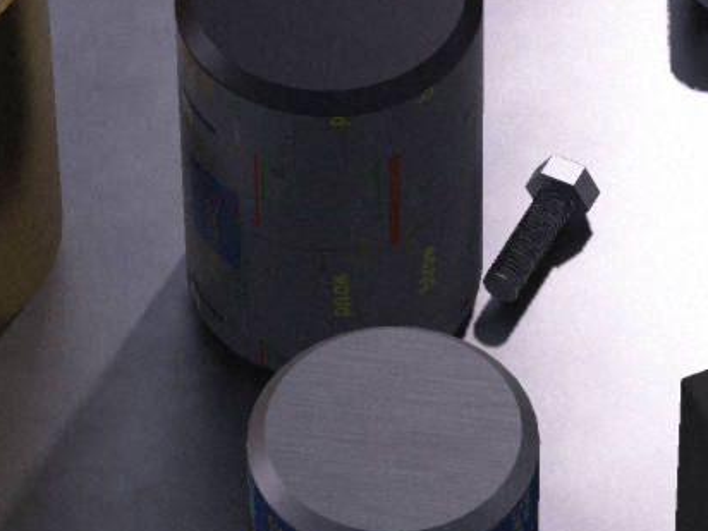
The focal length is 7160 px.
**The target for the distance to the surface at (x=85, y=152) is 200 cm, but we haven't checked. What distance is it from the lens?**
roughly 182 cm

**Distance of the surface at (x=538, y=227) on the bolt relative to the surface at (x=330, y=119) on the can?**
roughly 11 cm

